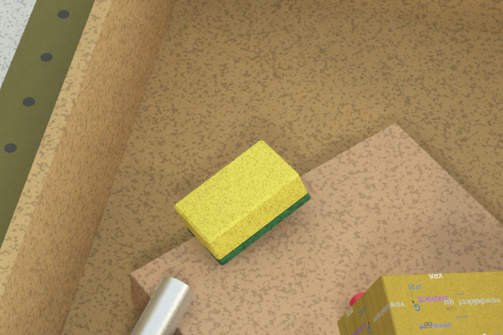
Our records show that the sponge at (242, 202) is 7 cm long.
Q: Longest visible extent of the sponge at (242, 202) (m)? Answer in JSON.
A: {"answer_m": 0.07}
